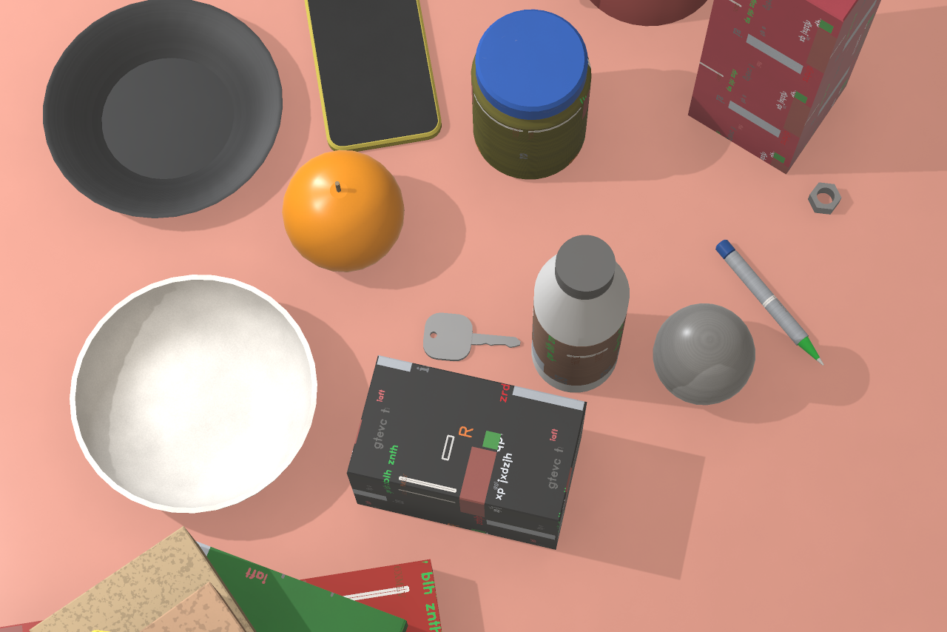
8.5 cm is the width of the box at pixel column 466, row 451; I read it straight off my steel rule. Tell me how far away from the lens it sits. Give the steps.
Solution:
True size = 8.5 cm, as given
Edge pixels: (359, 427), (572, 476)
Apparent size = sqrt((572 - 359)**2 + (476 - 427)**2) = 219 px
Focal length ~ 1860 px
Depth = focal length * true size / apparent size = 1860 * 8.5 / 219 = 72.2 cm
